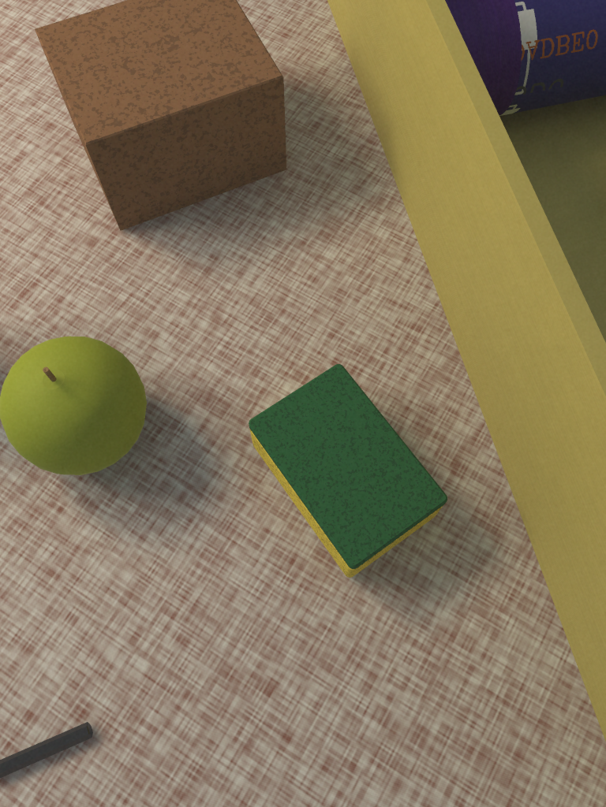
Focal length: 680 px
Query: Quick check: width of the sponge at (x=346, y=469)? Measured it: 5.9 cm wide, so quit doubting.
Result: 5.9 cm
